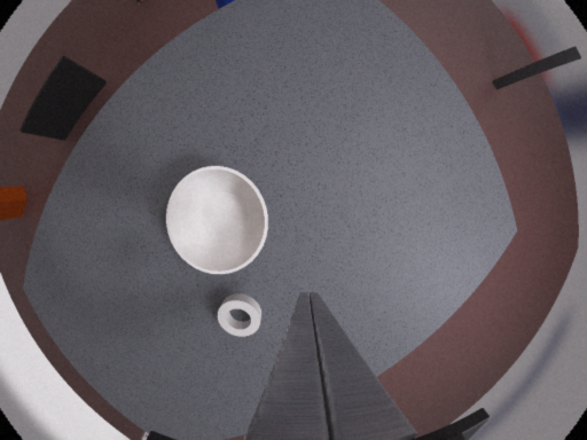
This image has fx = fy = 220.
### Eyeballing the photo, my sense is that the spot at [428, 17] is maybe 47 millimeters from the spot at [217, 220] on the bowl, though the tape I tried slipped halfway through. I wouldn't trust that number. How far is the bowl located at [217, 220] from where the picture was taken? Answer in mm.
242

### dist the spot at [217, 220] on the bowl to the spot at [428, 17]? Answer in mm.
2342

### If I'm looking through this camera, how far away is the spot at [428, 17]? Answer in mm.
1039

